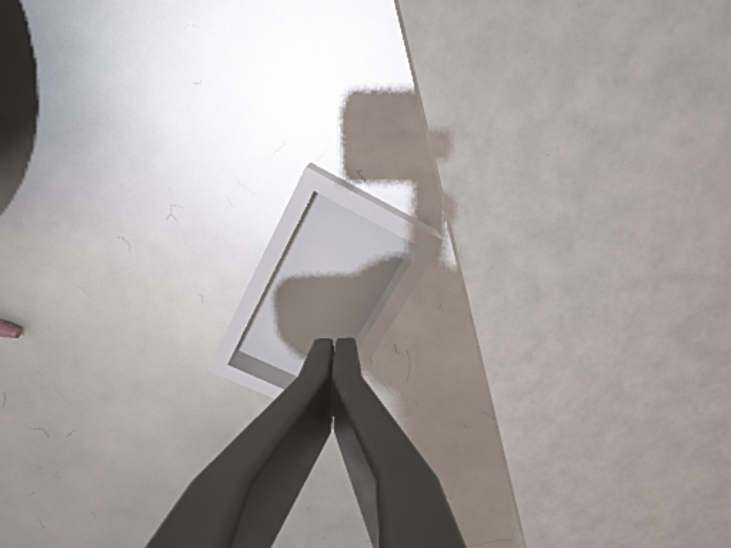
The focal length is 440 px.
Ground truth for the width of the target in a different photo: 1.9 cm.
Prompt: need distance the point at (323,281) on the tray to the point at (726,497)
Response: 159.1 cm

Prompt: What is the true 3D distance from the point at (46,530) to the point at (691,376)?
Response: 131.2 cm

